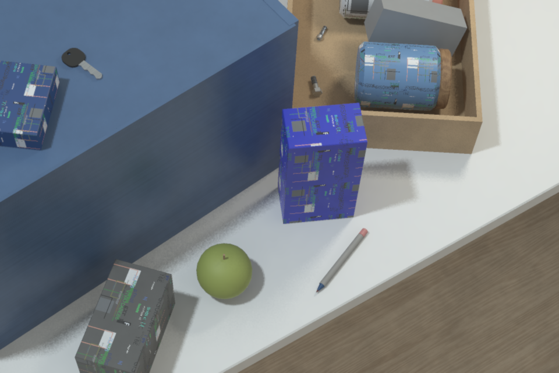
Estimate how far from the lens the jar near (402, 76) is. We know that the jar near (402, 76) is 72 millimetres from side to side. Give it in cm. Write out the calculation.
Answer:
Physical span = 7.2 cm (your figure)
Edge pixels: (401, 109), (405, 44)
Apparent span = √((405 - 401)² + (109 - 44)²) = 65 px
Focal length ≈ 1040 px
Depth = focal length · physical span / apparent span = 1040 · 7.2 / 65 = 115.2 cm
